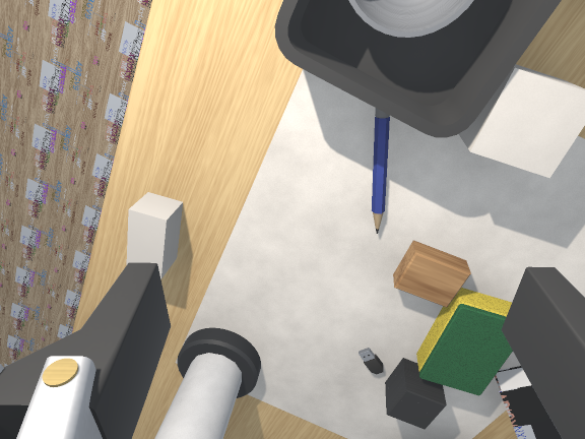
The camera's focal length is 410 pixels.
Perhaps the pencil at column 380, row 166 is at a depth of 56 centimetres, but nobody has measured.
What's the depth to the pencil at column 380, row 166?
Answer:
Approximately 31.7 centimetres.
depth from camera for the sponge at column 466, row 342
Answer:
Its depth is about 35.7 centimetres.
